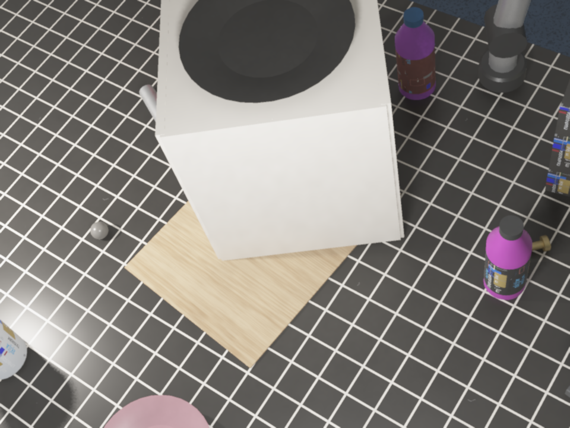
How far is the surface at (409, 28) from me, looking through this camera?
1.29 m.
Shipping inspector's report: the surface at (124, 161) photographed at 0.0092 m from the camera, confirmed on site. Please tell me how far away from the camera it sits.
0.0092 m can't be right. It looks like about 1.44 m.
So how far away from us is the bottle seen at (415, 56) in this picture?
1.31 m.
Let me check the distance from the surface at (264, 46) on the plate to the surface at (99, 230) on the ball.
0.45 m.
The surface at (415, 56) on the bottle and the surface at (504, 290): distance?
0.39 m.
